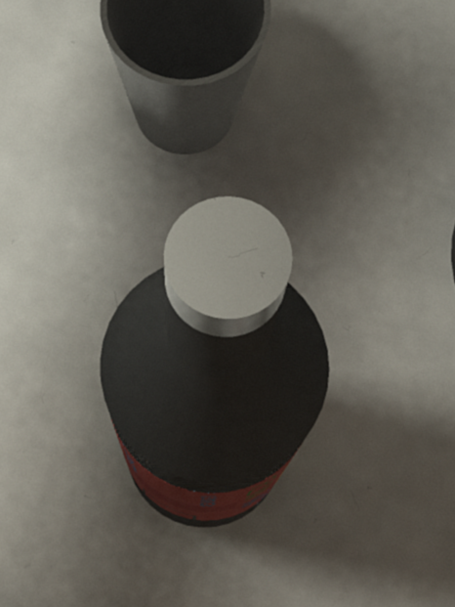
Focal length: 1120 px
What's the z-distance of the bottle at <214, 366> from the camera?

30 cm from the camera.

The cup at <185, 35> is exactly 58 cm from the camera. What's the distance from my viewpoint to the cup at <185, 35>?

58 cm, going by the figure you gave.

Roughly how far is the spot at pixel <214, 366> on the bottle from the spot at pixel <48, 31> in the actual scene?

36 cm

